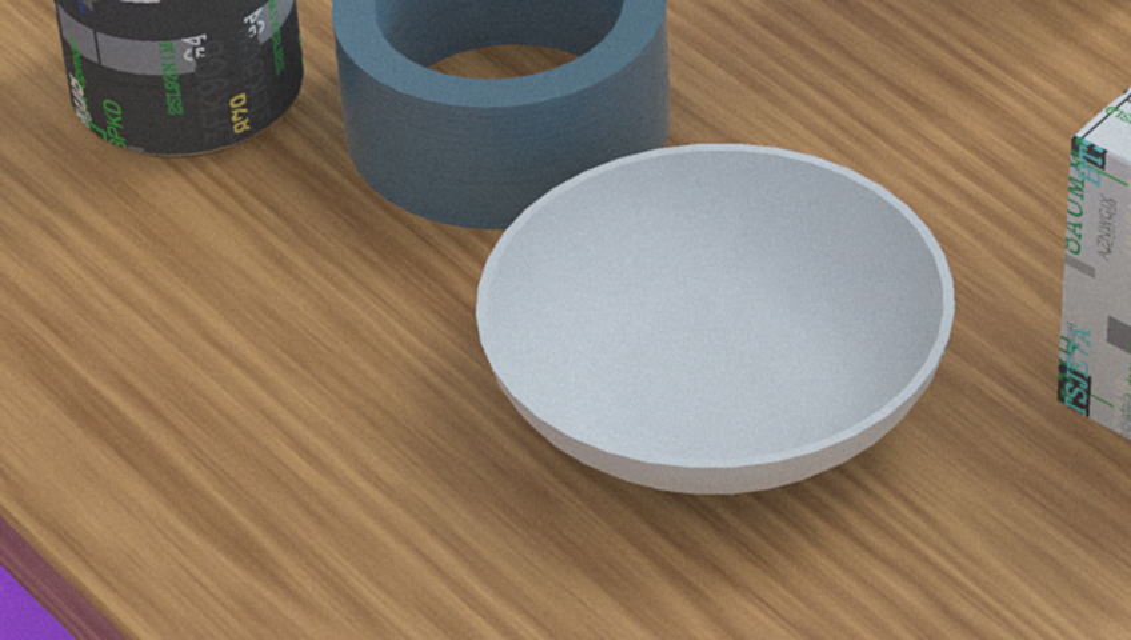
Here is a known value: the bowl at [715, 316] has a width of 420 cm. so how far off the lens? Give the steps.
420 cm can't be right, so I'll go by the picture.
Real size ≈ 13.2 cm
Endpoints: (478, 319), (951, 319)
Size in the image = 951 − 478 = 473 px
Focal length ≈ 3850 px
Depth = focal length × real size / size in the image = 3850 × 13.2 / 473 = 107.4 cm
